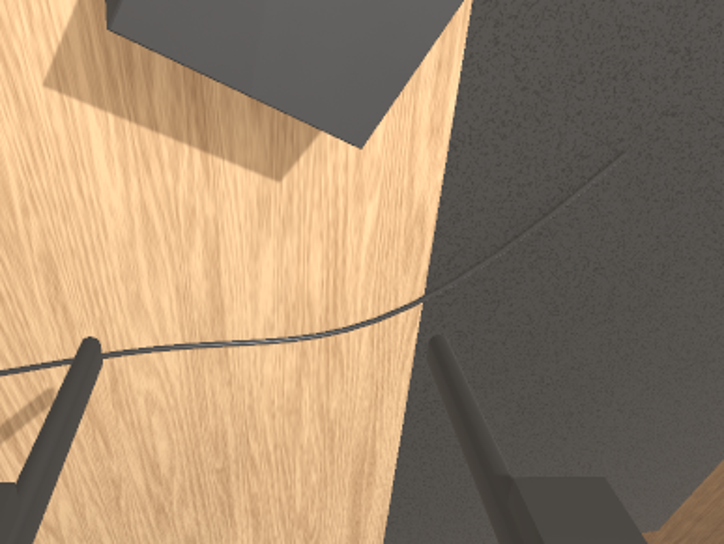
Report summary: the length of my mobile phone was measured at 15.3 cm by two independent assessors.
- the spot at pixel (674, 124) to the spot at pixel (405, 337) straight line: 18 cm
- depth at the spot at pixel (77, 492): 37.3 cm
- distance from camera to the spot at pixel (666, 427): 56 cm
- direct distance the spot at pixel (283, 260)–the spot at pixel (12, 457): 19.2 cm
